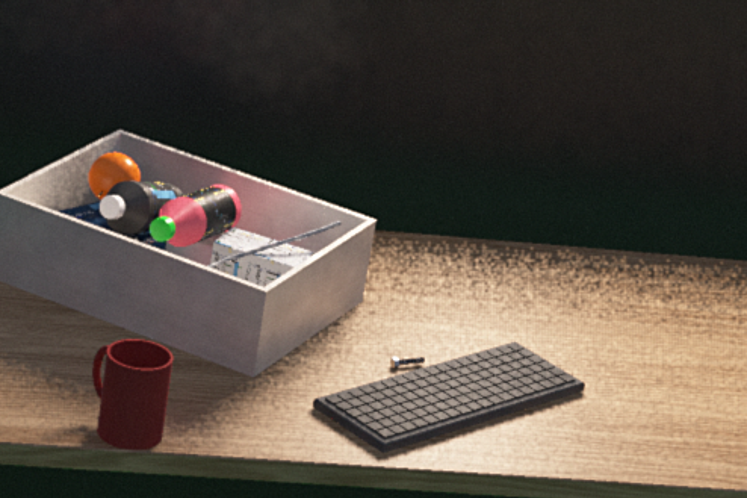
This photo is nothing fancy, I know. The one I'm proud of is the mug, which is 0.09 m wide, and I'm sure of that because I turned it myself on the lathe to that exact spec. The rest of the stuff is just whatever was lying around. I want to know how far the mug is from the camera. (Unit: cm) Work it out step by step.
Real span ≈ 9.0 cm (as stated)
Endpoints: (95, 389), (167, 399)
Apparent span = √((167 - 95)² + (399 - 389)²) = 73 px
Focal length ≈ 2840 px
Depth = focal length × real span / apparent span = 2840 × 9.0 / 73 = 350.1 cm
